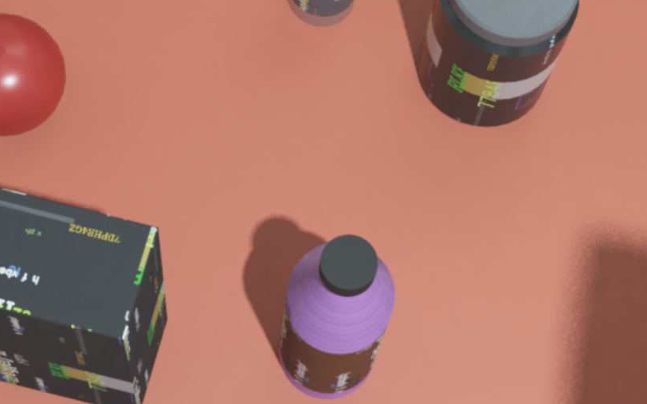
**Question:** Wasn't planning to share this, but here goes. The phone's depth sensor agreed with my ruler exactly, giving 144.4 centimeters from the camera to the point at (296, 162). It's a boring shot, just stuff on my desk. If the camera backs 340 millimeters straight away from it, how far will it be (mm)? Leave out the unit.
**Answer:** 1784

